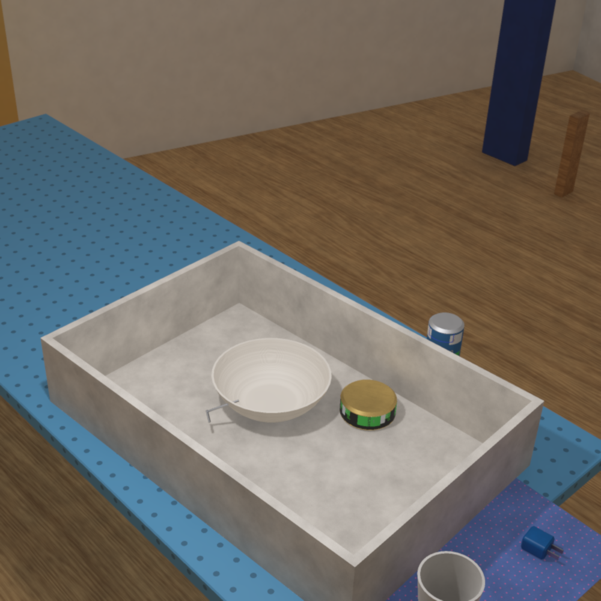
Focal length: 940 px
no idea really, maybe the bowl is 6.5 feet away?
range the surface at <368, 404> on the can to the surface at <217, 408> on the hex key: 0.7 feet
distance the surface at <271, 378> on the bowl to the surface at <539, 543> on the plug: 1.6 feet
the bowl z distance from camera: 4.9 feet
